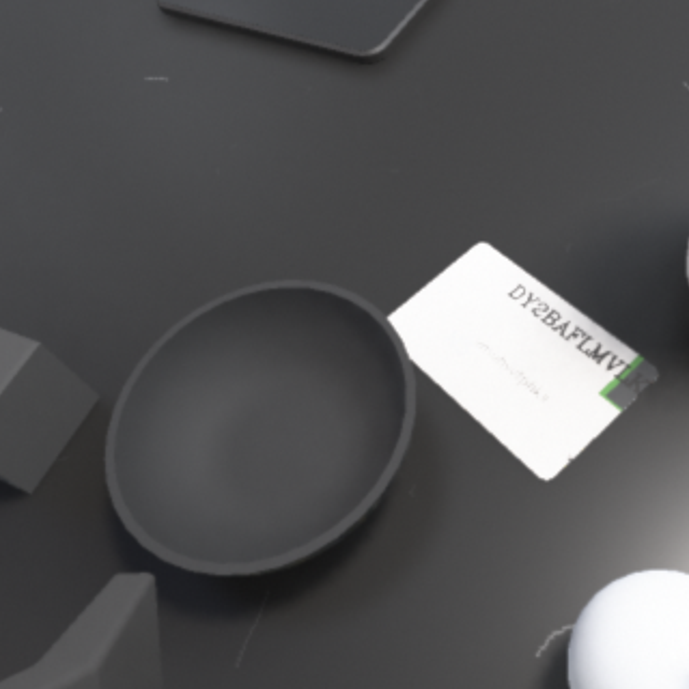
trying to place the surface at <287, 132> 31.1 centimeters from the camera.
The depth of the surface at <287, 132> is 35.7 centimeters.
